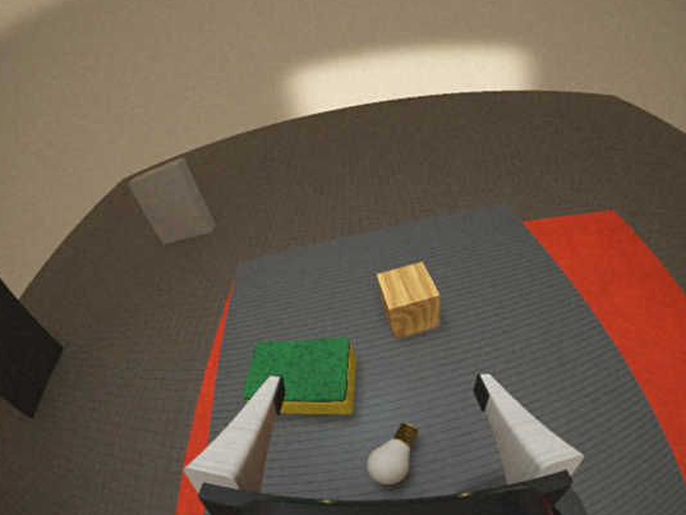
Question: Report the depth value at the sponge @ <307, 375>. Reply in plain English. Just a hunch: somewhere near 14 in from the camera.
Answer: Relative to the camera, the sponge @ <307, 375> sits at a depth of 10.4 in.

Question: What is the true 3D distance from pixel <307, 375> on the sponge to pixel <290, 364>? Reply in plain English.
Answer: In the real scene, pixel <307, 375> on the sponge and pixel <290, 364> are separated by 0.8 in, point to point.

